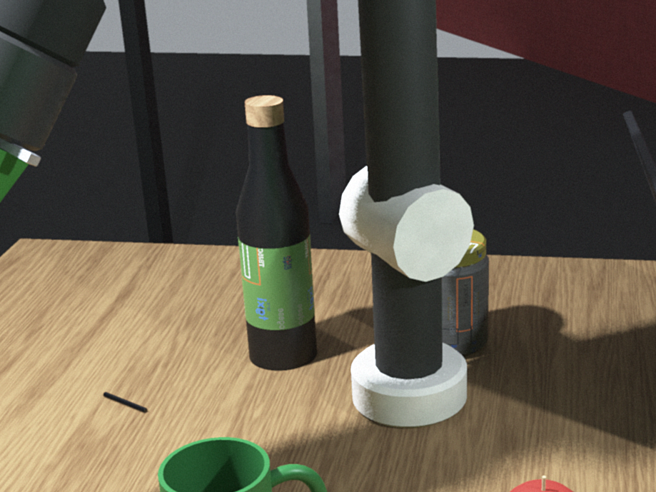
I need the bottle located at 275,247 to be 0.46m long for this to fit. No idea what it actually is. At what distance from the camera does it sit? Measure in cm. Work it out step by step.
Actual size ≈ 23.6 cm
Edges: (264, 95), (282, 370)
Size in the image = √((282 − 264)² + (370 − 95)²) = 276 px
Focal length ≈ 1140 px
Distance from the camera = focal length × actual size ÷ size in the image = 1140 × 23.6 ÷ 276 = 97.5 cm
